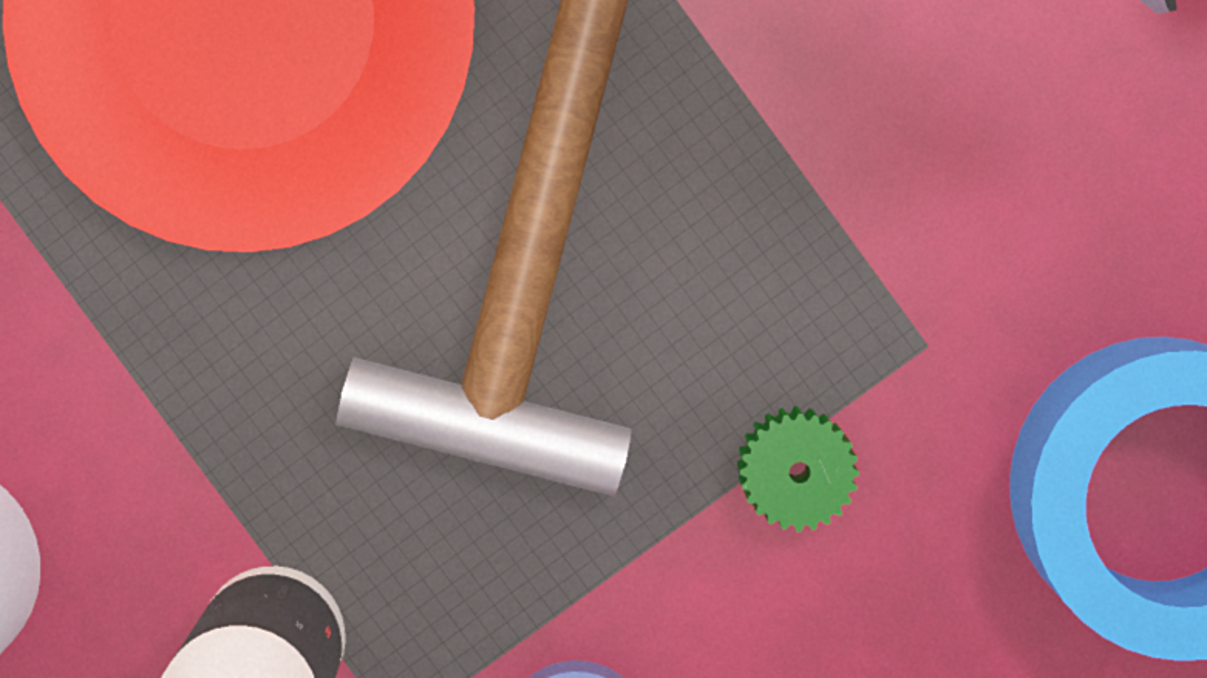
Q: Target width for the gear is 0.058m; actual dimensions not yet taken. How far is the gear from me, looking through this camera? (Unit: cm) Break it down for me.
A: Physical size ~ 4.4 cm
Edge pixels: (751, 503), (842, 434)
Apparent size = sqrt((842 - 751)**2 + (503 - 434)**2) = 114 px
Focal length ~ 2580 px
Distance = focal length * physical size / apparent size = 2580 * 4.4 / 114 = 99.6 cm
